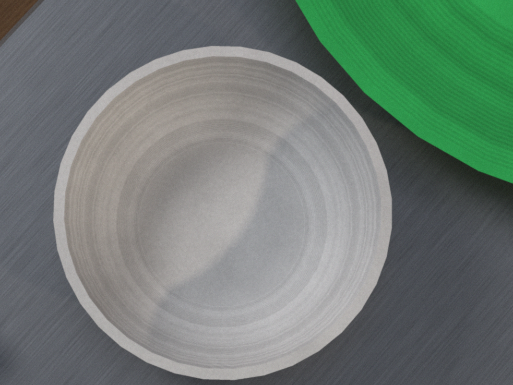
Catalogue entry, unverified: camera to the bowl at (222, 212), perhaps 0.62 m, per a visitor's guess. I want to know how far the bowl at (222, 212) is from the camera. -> 0.44 m
